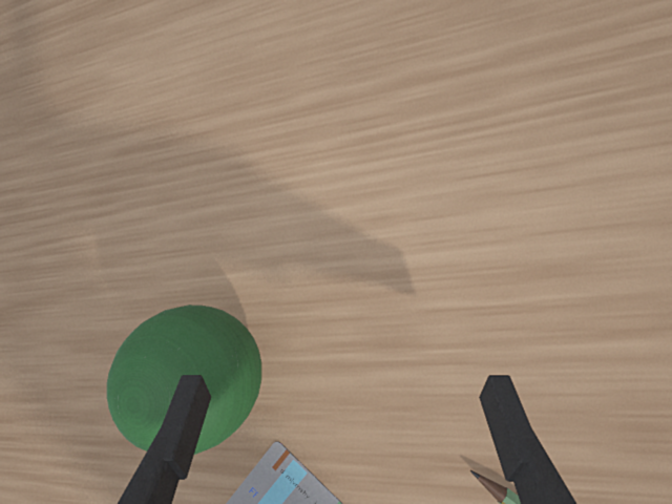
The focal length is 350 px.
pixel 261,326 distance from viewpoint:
195 millimeters
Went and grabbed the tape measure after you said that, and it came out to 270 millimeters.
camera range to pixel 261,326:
270 millimeters
